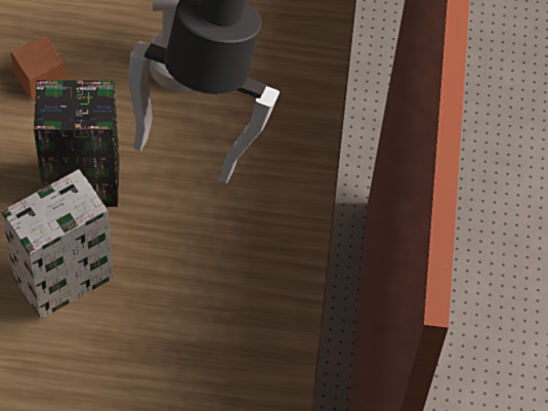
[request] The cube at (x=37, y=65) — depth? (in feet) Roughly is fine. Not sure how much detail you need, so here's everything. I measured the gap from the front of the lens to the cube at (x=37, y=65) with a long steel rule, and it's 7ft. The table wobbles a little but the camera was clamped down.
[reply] 7
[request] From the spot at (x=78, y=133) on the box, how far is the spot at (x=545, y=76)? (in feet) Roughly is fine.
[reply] 5
